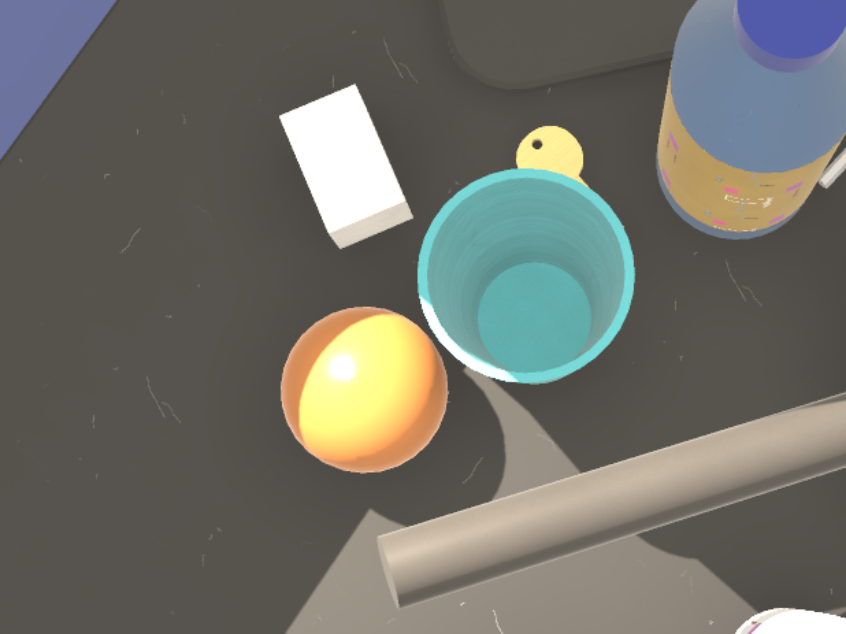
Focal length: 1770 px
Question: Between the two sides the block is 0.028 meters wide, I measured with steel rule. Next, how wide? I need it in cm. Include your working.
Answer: Physical span = 2.8 cm, as given
Answer: 2.8 cm
